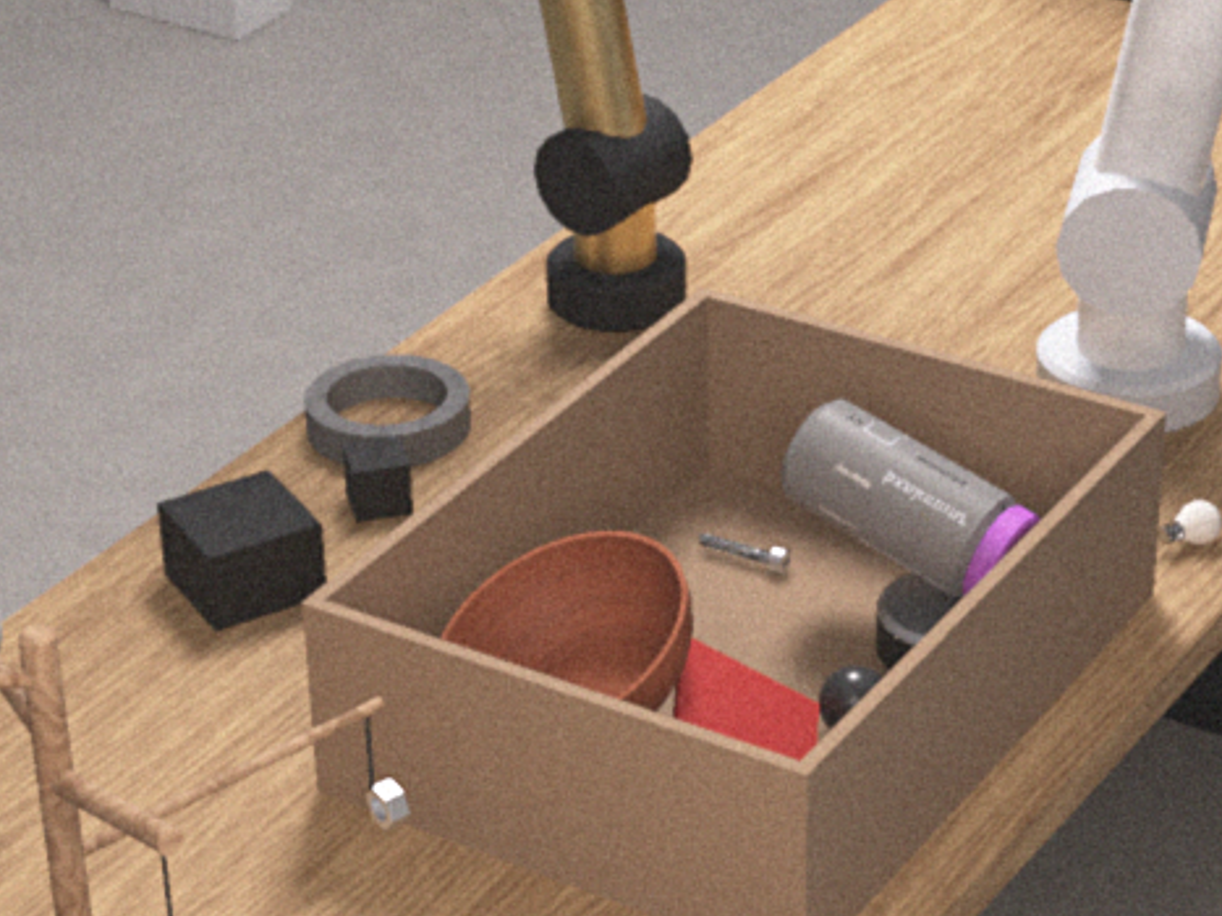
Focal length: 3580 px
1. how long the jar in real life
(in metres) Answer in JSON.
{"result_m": 0.13}
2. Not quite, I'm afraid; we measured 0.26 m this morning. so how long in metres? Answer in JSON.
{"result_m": 0.26}
